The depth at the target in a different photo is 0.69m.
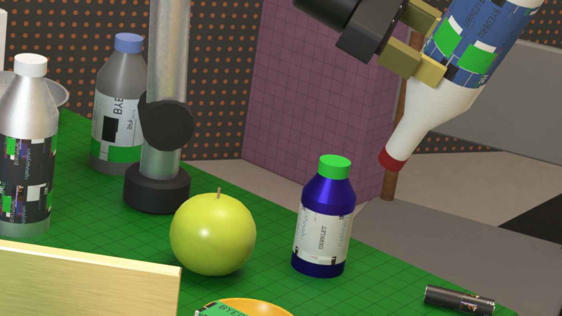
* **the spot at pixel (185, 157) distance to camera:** 3.98m
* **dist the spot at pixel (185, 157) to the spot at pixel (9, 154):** 2.74m
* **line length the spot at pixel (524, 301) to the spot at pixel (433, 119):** 1.07m
